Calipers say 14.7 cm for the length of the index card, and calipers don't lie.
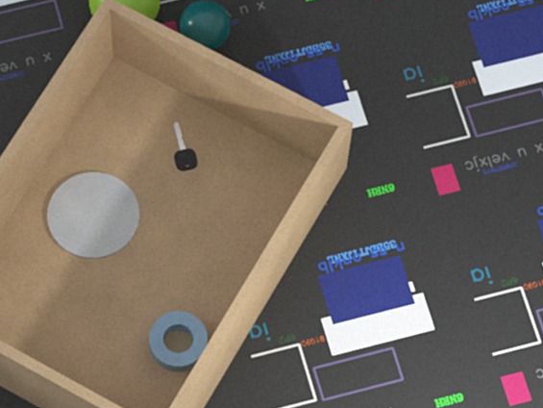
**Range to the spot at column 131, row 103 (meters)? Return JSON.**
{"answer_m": 2.66}

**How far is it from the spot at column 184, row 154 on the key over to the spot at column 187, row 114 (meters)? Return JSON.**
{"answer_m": 0.05}

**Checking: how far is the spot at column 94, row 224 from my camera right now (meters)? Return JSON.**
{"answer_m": 2.6}

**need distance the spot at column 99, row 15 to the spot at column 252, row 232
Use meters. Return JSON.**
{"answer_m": 0.28}

